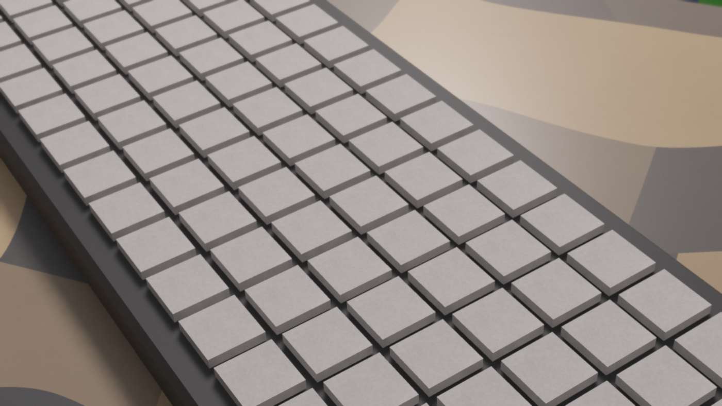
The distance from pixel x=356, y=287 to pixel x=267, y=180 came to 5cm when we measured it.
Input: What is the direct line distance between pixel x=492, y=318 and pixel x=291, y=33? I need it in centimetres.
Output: 15
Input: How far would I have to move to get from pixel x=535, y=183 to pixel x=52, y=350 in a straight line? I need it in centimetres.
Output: 14
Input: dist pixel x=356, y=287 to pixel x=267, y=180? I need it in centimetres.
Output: 5
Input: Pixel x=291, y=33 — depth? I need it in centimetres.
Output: 37
